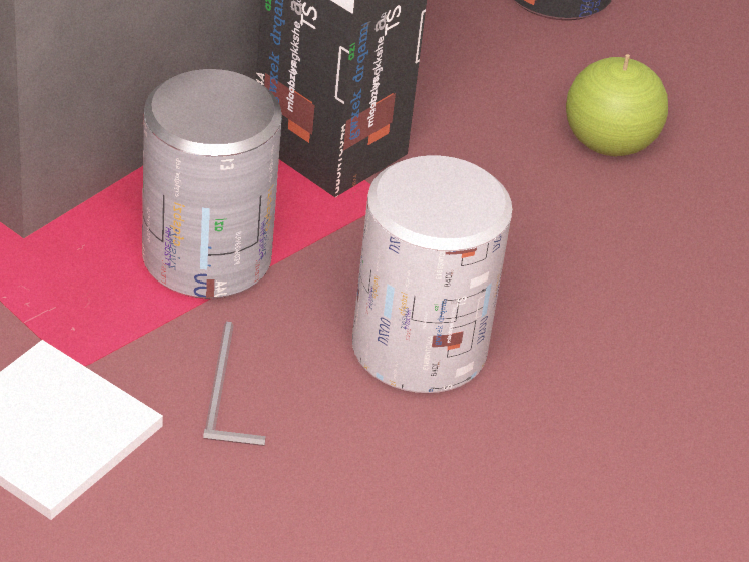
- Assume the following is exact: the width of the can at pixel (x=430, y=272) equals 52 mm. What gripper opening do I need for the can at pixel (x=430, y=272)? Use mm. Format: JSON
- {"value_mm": 52}
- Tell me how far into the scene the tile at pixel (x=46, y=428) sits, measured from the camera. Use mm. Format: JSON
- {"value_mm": 767}
